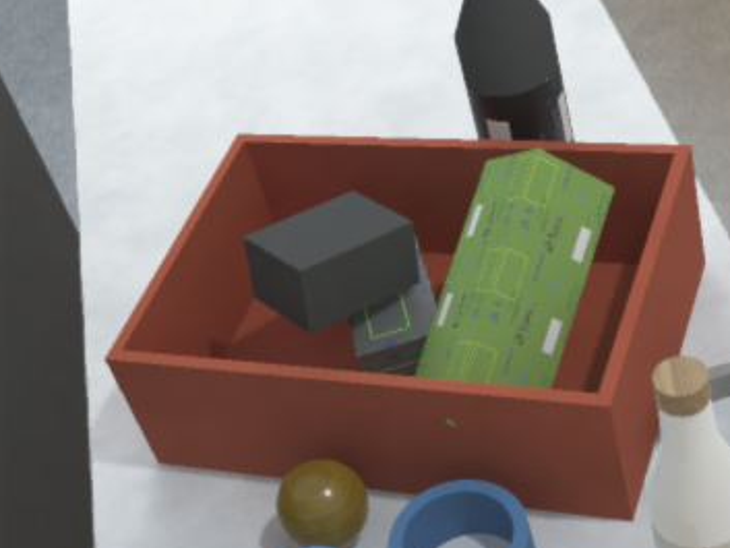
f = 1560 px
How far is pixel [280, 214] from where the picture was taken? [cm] 135.2
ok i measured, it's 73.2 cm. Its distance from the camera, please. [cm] 73.2
